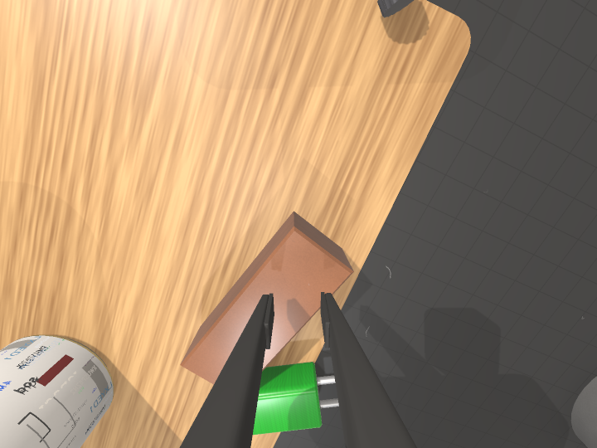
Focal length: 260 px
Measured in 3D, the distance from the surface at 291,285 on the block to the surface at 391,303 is 79 mm.
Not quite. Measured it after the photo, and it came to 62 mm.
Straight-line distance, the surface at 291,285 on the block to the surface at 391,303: 62 mm.
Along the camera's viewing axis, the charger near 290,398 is 123 mm out.
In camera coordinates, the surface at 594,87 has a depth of 107 mm.
